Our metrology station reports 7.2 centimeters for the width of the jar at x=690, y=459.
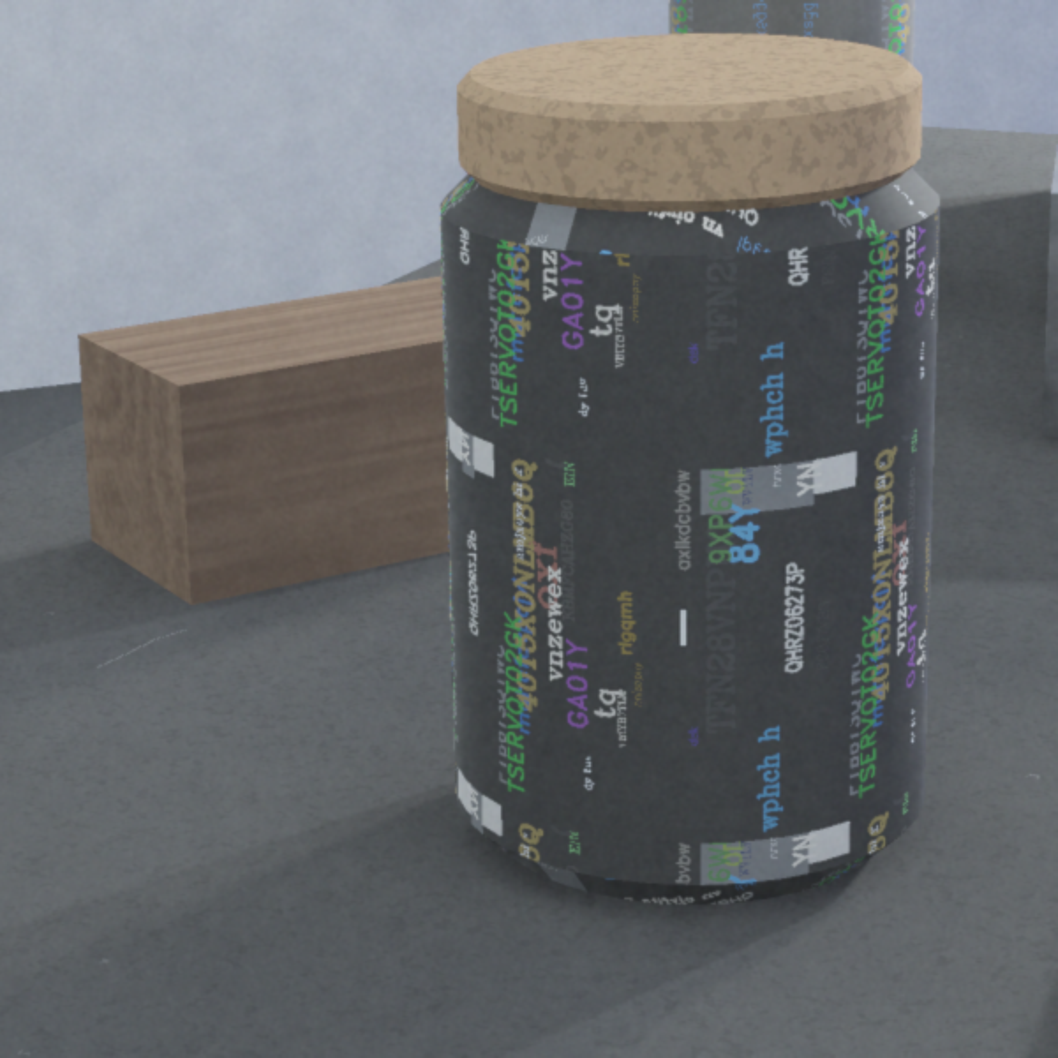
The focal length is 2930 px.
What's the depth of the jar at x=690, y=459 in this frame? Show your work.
Actual span ≈ 7.2 cm, as given
Endpoints: (447, 469), (931, 469)
Span in pixels = 931 − 447 = 484 px
Distance from the camera = focal length × actual span / span in pixels = 2930 × 7.2 / 484 = 43.6 cm
